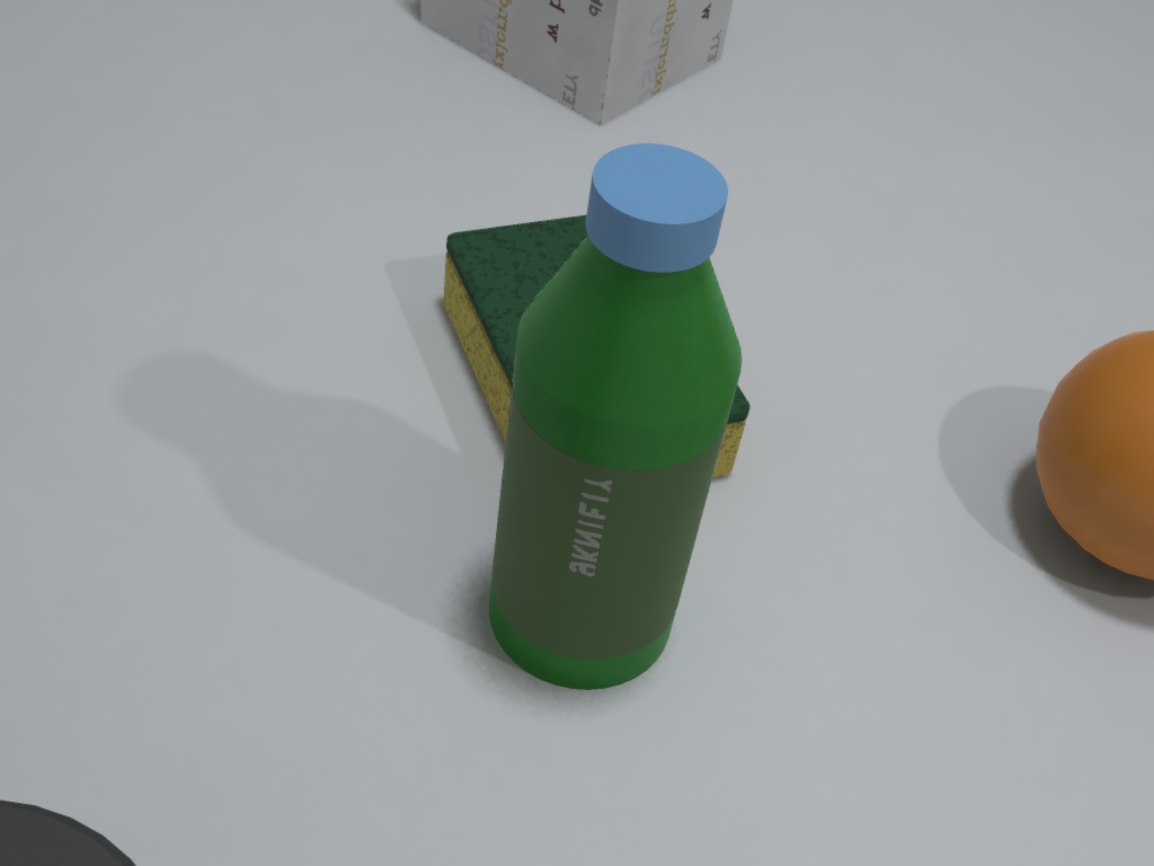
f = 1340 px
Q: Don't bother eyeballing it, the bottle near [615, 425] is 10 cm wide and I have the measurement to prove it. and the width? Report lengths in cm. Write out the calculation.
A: True size ≈ 10.0 cm (given)
So the width is 10.0 cm.
